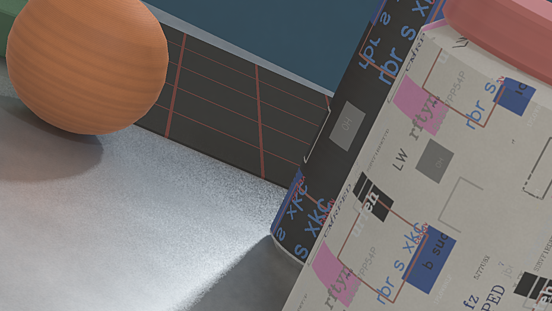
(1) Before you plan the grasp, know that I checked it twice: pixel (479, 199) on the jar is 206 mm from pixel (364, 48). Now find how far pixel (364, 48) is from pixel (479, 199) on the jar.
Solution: 206 mm.
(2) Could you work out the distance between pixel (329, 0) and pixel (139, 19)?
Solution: 924 mm.
